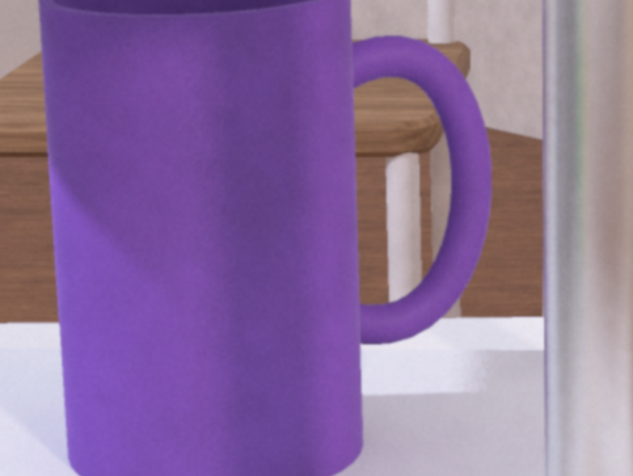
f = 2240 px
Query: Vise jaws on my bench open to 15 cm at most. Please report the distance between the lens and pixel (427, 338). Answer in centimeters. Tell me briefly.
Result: Along the camera's viewing axis, pixel (427, 338) is 68 cm out.
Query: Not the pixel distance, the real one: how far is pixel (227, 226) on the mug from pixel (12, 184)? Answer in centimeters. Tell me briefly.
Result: The direct distance between pixel (227, 226) on the mug and pixel (12, 184) works out to 327 cm.
